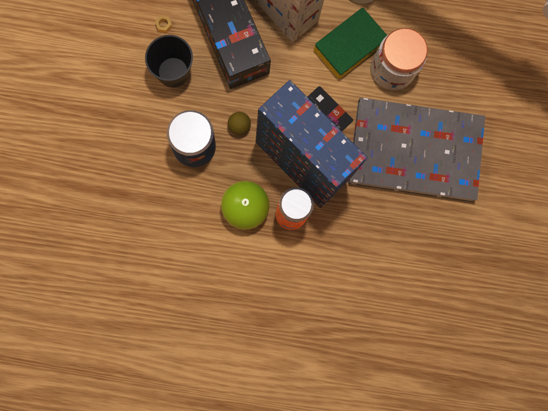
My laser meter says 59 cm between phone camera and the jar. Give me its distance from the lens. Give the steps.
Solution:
Depth ≈ 59.0 cm (given)
There's nothing to calculate: the depth is 59.0 cm.
